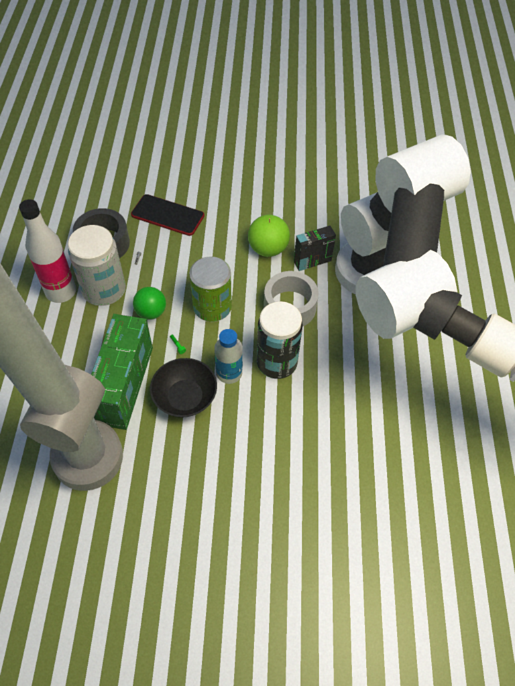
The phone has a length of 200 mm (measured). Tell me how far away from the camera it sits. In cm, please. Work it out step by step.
Actual size ~ 20.0 cm (as stated)
Endpoints: (136, 204), (199, 224)
Apparent size = sqrt((199 - 136)**2 + (224 - 204)**2) = 66 px
Focal length ~ 660 px
Depth = focal length * actual size / apparent size = 660 * 20.0 / 66 = 200.0 cm
